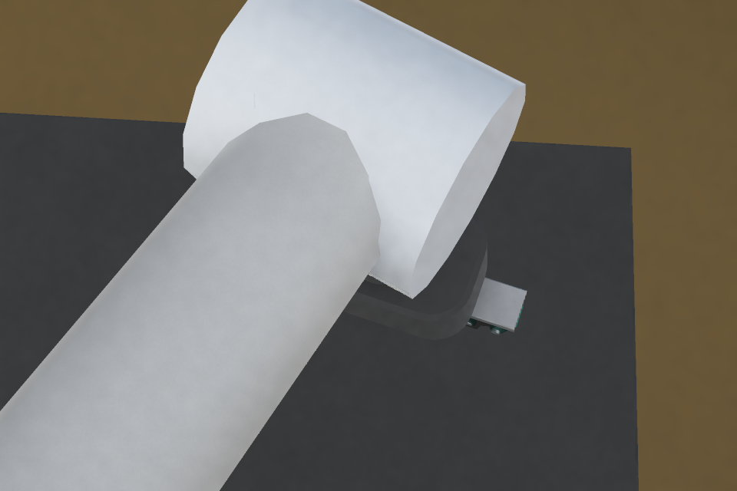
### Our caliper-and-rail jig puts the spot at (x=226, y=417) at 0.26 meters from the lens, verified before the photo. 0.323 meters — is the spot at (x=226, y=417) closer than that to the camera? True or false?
True.

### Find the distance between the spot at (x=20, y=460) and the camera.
0.239 meters.

